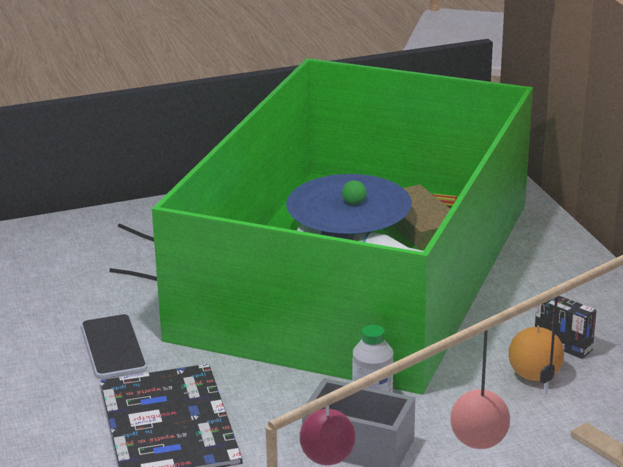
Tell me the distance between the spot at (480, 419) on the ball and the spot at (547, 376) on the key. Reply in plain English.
Straight line: 13 centimeters.

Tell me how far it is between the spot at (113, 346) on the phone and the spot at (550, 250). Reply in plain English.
About 73 centimeters apart.

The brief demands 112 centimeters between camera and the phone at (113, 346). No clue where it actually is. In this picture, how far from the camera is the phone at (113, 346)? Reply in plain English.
I'd say 207 centimeters.

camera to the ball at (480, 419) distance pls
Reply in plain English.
The camera is 157 centimeters from the ball at (480, 419).

